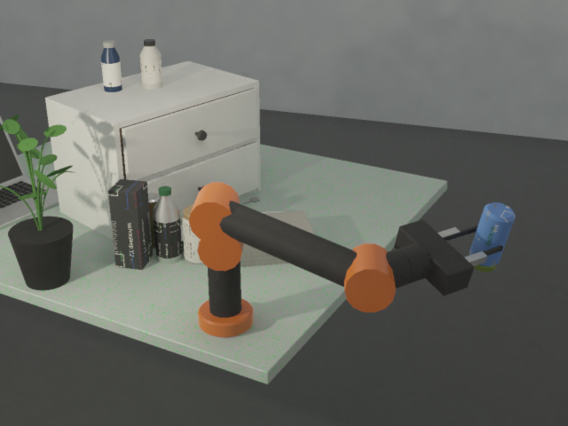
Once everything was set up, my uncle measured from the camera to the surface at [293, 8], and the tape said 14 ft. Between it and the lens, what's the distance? 14 ft
